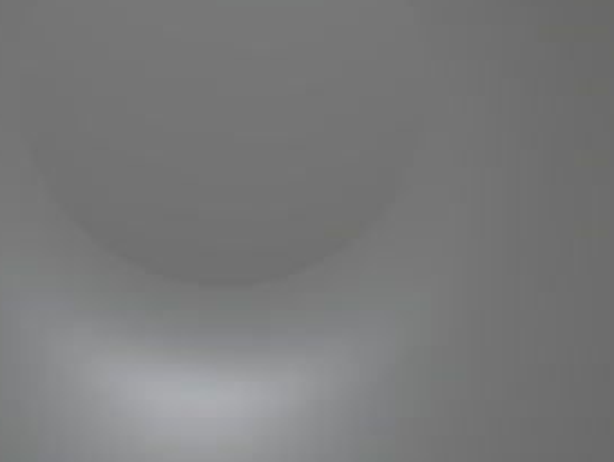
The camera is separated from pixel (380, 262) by 0.251 meters.
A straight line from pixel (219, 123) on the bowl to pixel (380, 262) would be 0.04 meters long.
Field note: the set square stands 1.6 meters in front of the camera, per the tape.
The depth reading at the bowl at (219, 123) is 0.244 meters.
